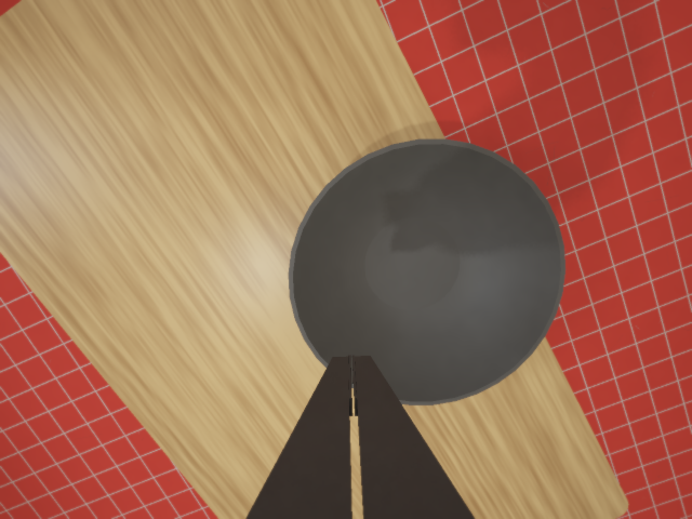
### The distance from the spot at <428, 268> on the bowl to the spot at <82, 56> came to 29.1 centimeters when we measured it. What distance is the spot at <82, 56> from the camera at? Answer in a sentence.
It's 24.8 centimeters away.

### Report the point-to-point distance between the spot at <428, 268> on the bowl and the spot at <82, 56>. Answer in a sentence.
That's given as 29.1 centimeters.

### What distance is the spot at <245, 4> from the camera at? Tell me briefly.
24 centimeters from the camera.

